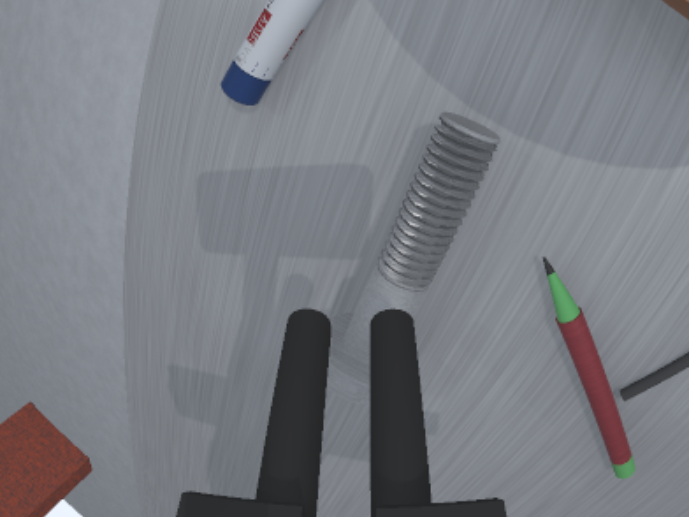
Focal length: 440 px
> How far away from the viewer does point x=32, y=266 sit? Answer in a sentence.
The depth is 154.7 cm.
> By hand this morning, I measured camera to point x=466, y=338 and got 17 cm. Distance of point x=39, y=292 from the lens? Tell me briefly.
160.1 cm.
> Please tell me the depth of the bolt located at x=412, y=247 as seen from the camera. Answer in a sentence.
It's 13.2 cm away.
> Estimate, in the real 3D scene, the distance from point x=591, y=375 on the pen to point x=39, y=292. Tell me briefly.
202.5 cm
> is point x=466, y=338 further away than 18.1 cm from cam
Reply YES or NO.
NO
